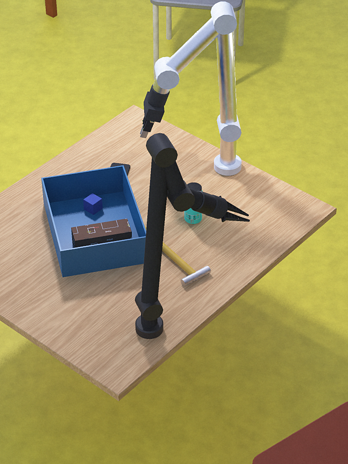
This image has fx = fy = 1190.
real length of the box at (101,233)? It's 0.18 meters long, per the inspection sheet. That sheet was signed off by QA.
0.18 meters end to end.

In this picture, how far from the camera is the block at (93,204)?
That's 3.76 meters.

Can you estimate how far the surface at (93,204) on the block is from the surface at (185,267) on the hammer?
0.39 meters

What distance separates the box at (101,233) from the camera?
The camera is 3.62 meters from the box at (101,233).

